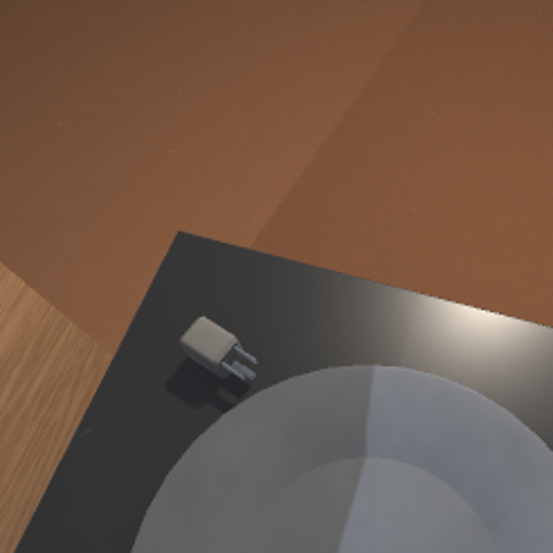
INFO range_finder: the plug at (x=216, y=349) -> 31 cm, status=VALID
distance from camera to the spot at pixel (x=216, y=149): 150.7 cm
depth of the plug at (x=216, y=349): 31 cm
